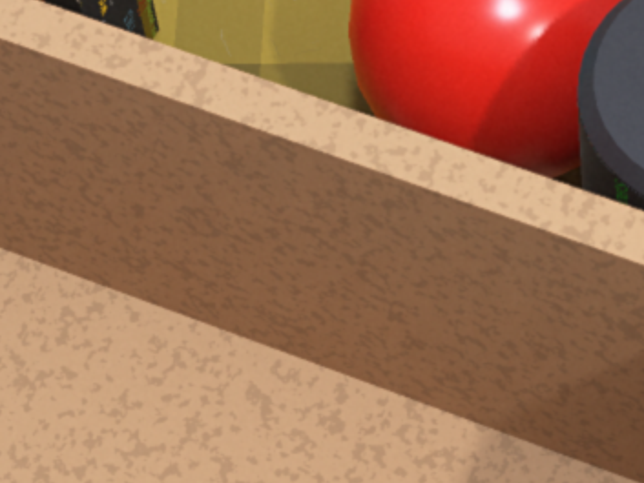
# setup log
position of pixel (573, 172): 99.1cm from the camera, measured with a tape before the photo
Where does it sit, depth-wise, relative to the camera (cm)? 99.1 centimetres.
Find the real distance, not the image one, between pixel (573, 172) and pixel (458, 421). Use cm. 8 centimetres.
